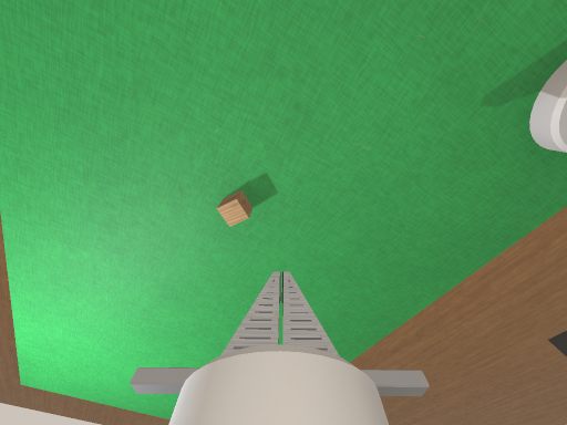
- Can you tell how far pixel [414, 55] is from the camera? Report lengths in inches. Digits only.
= 6.5
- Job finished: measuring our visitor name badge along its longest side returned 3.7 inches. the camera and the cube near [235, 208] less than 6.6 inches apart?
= nope
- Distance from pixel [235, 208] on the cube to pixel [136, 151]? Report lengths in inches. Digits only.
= 4.6
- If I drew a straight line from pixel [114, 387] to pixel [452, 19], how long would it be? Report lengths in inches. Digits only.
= 31.4
